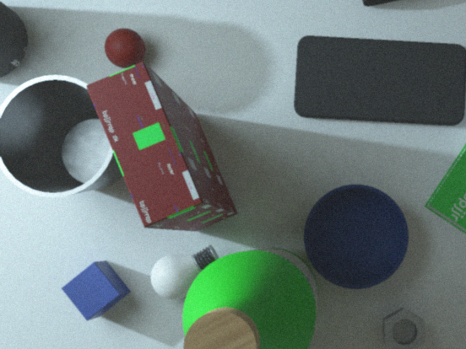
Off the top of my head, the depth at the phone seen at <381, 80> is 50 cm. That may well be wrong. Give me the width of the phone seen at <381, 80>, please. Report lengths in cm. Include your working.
Distance ~ 59.6 cm
Edges: (378, 121), (383, 40)
Apparent span = sqrt((383 - 378)**2 + (121 - 40)**2) = 81 px
Focal length ~ 720 px
True span = distance * apparent span / focal length = 59.6 * 81 / 720 = 6.7 cm
